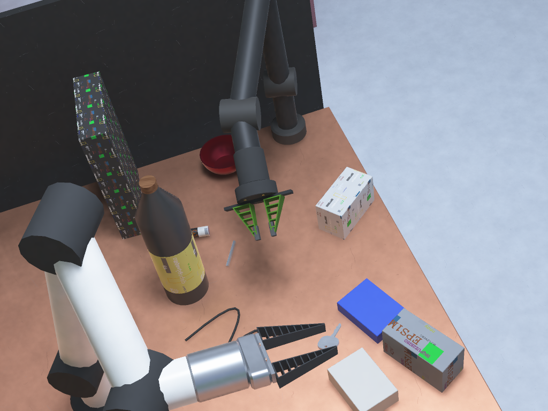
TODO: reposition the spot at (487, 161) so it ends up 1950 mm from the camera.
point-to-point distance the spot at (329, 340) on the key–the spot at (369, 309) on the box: 352 mm
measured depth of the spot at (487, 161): 2600 mm
